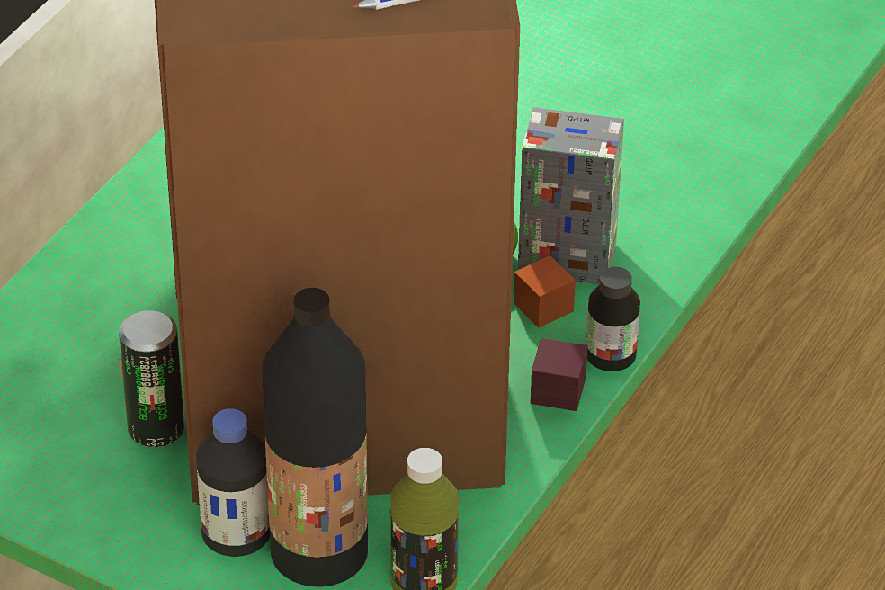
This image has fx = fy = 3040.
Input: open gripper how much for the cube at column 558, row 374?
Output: 5 centimetres
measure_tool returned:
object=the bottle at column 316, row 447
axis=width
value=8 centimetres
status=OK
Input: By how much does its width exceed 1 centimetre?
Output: 7 centimetres
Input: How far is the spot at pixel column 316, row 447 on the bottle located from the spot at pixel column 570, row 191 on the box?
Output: 43 centimetres
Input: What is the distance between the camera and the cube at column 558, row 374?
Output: 262 centimetres
